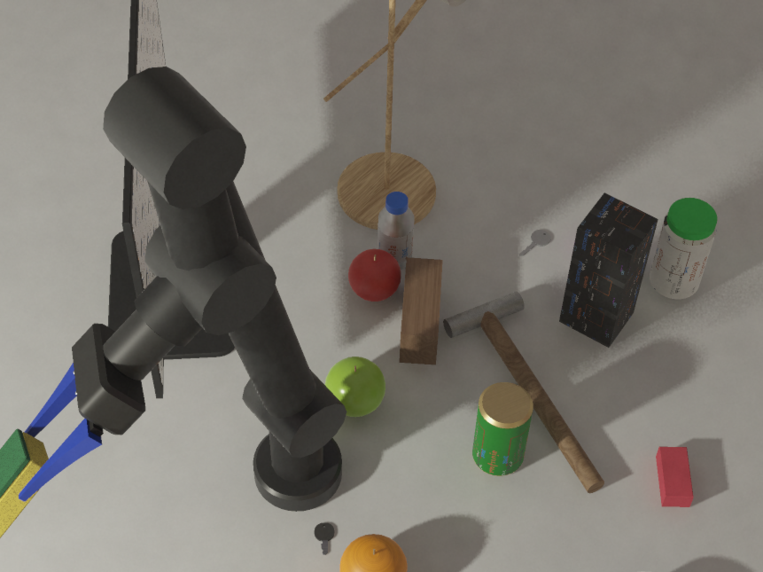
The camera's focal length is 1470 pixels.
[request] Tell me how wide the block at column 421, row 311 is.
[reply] around 5 cm
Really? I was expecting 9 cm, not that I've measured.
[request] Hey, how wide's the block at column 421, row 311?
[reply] around 5 cm
